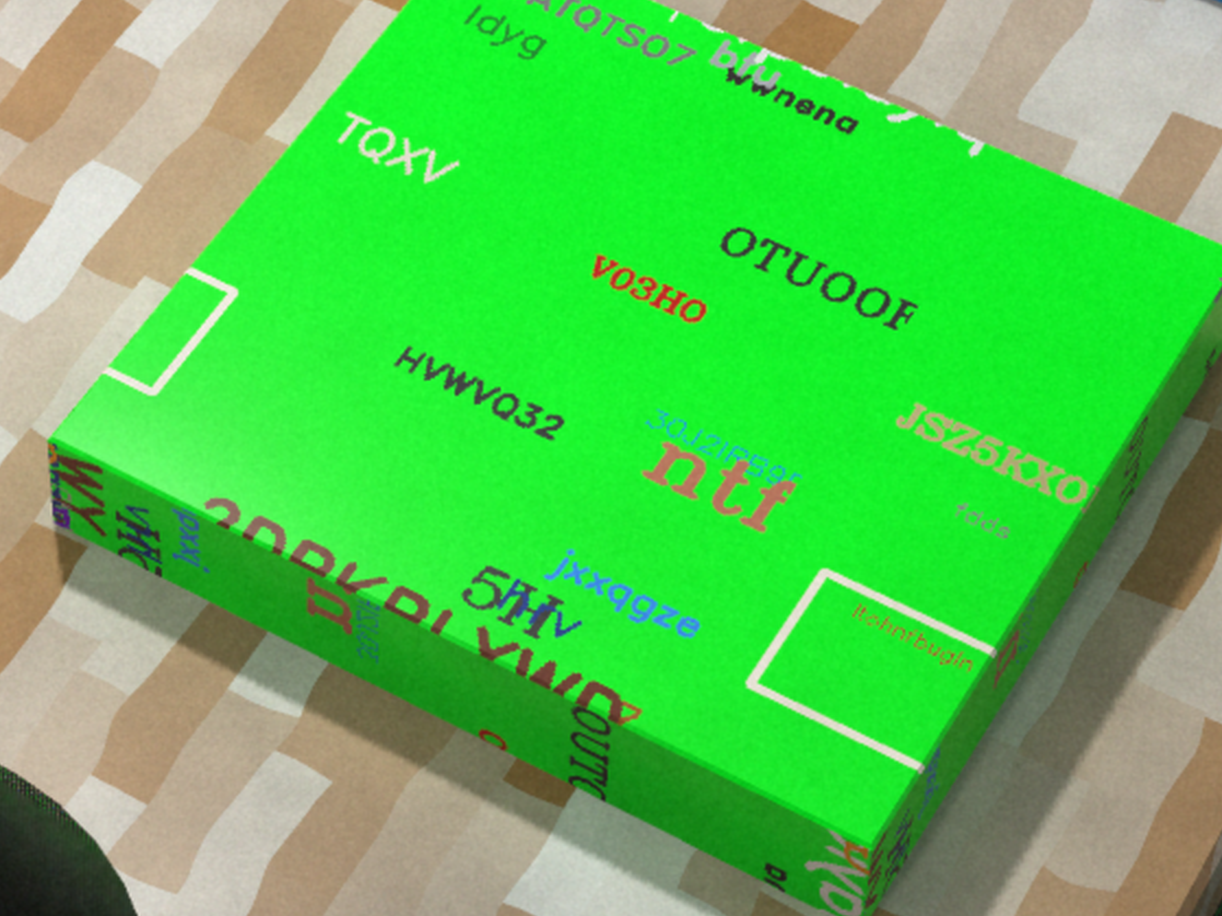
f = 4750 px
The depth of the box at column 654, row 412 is 93.5 centimetres.
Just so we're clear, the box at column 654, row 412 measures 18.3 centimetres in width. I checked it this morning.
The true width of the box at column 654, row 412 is 18.3 centimetres.
